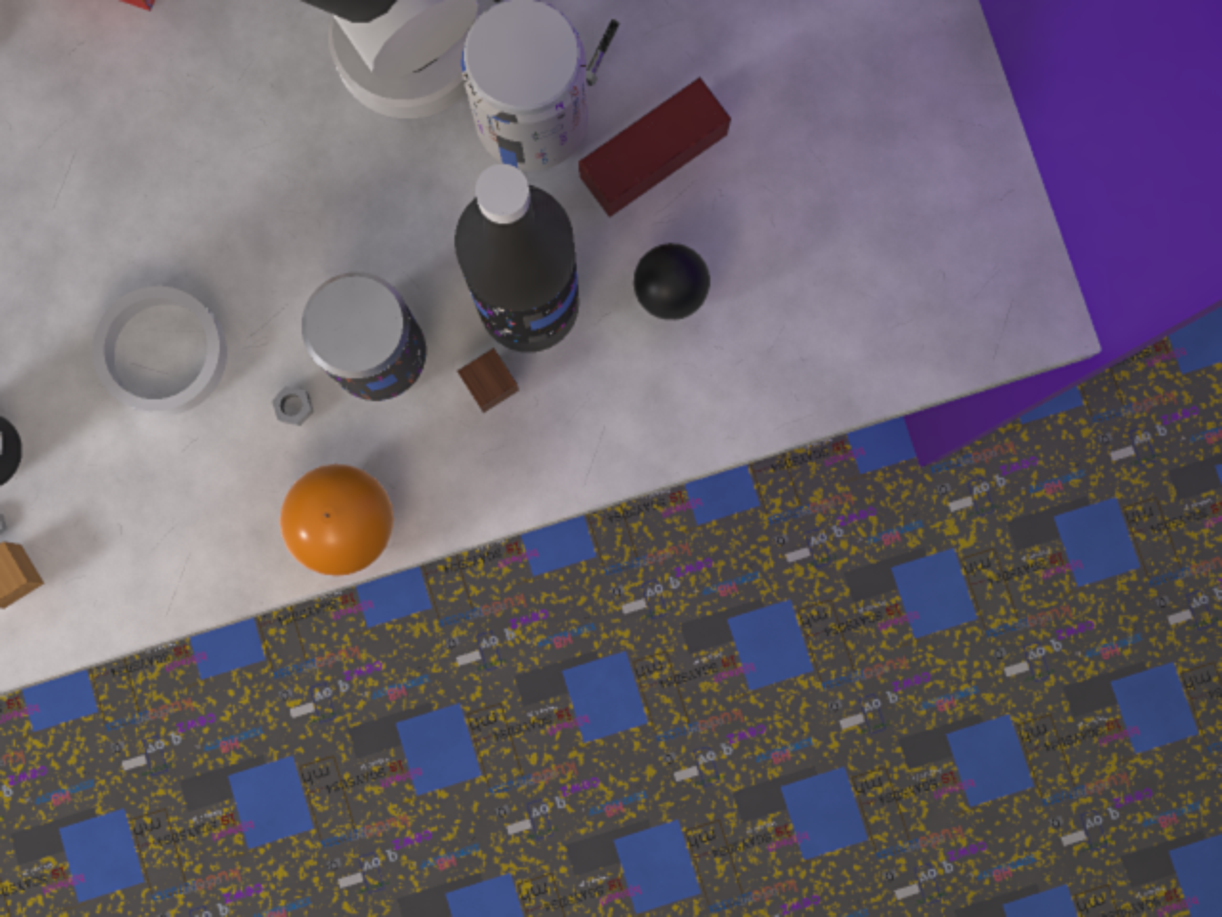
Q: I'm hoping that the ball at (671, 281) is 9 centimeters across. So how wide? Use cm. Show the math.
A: Distance ≈ 114.8 cm
Edges: (634, 281), (709, 281)
Size in the image = 709 - 634 = 75 px
Focal length ≈ 1590 px
Real size = distance * size in the image / focal length = 114.8 * 75 / 1590 = 5.4 cm
